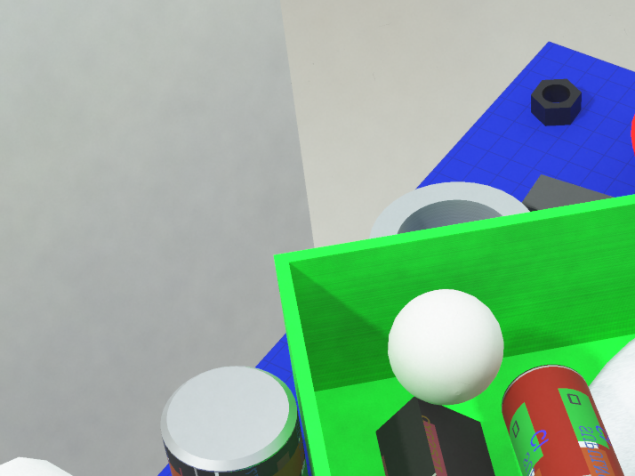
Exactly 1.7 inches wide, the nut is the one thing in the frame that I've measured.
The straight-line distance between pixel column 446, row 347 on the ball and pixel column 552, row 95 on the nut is 17.2 inches.
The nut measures 1.7 inches across.
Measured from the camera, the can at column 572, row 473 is 44.1 inches away.
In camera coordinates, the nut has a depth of 60.6 inches.
